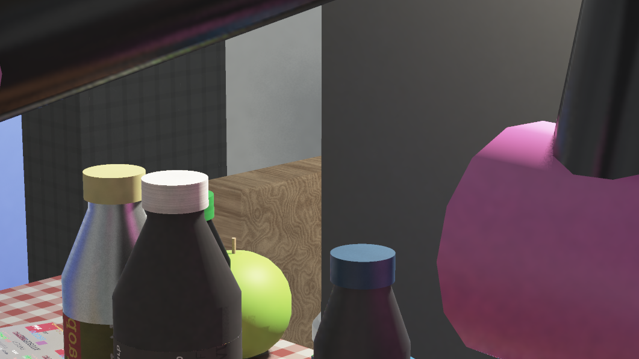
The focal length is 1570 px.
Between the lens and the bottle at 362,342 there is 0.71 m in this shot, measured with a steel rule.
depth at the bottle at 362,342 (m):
0.71
